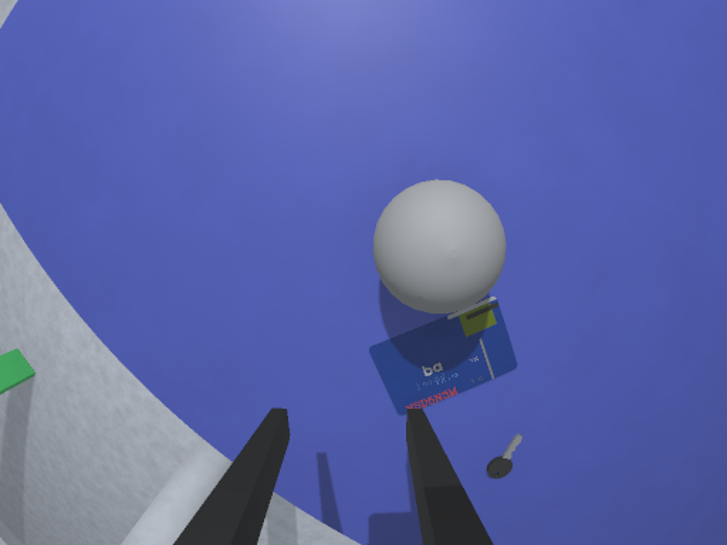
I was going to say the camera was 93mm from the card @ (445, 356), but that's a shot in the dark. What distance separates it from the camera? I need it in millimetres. 224
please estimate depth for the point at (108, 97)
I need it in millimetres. 204
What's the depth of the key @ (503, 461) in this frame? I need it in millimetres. 232
